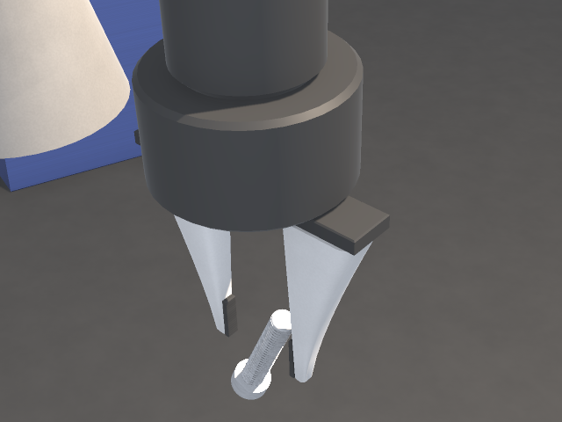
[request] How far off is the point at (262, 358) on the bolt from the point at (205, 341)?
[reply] They're about 112.5 centimeters apart.
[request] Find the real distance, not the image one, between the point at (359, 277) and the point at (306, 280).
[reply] approx 131.2 centimeters
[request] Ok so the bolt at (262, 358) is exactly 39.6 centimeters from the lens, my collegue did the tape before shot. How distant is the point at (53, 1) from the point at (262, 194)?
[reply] Straight line: 13.2 centimeters.
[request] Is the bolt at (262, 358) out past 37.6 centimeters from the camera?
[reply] yes
